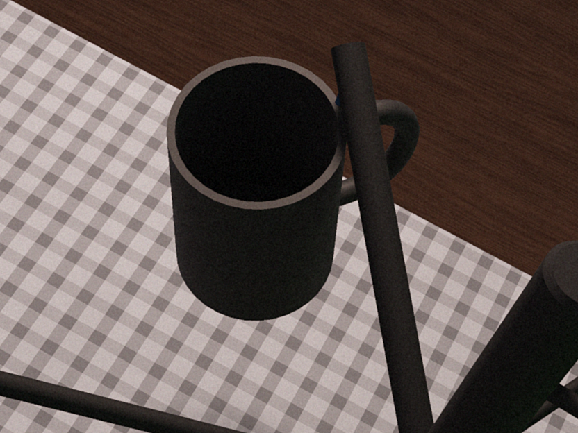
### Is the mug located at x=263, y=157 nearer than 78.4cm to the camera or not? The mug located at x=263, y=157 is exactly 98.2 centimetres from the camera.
no

